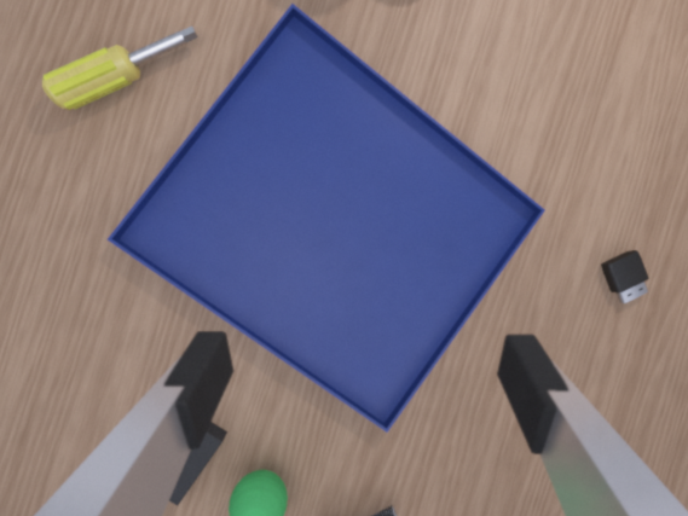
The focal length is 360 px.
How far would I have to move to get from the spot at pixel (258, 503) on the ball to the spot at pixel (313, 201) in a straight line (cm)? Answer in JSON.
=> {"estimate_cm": 22.5}
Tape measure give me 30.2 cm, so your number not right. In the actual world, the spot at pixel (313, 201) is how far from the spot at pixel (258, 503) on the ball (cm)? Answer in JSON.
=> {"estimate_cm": 30.2}
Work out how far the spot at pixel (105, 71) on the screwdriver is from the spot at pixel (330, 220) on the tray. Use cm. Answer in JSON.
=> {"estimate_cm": 25.2}
